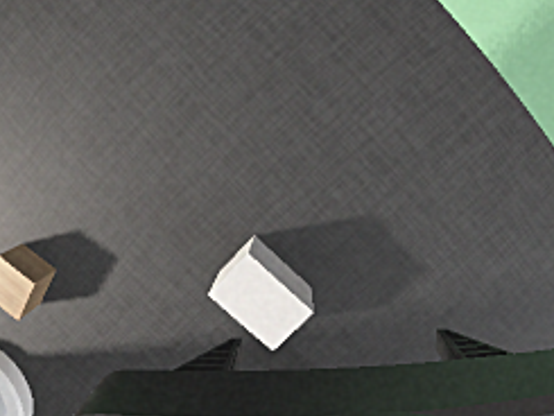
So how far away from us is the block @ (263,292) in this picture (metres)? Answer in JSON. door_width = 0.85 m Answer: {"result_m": 0.26}
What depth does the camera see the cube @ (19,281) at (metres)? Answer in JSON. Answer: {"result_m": 0.28}
